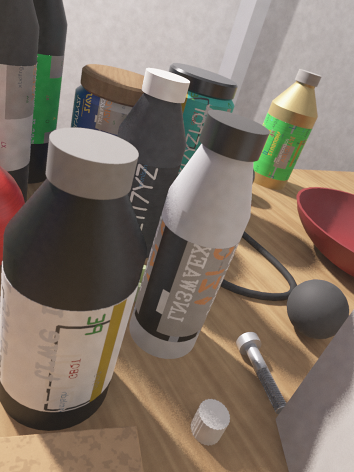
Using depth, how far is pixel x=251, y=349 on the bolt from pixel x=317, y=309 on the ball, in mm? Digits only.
56

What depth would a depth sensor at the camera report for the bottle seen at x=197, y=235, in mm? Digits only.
176

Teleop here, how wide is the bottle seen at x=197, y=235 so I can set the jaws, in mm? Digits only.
42

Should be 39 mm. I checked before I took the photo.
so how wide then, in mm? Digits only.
39

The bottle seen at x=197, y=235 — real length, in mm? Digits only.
133

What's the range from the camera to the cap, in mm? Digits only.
167

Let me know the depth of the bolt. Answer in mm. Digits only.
217

